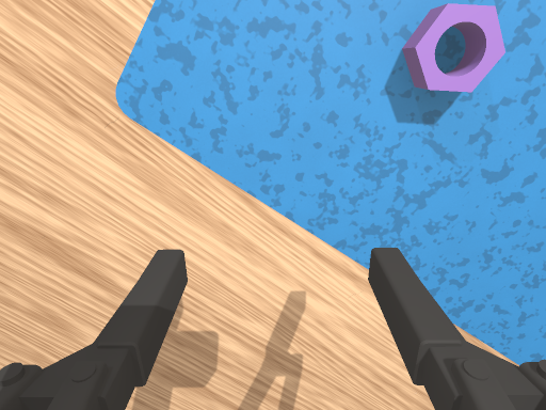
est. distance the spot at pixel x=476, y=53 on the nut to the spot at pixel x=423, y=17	0.03 m
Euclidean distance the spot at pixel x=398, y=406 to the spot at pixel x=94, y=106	0.28 m
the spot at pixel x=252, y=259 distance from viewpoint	0.2 m
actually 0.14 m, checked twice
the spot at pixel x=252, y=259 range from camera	0.14 m
